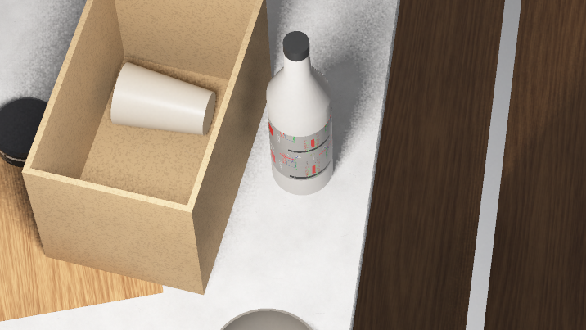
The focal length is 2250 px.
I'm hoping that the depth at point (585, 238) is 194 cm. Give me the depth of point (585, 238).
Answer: 352 cm.
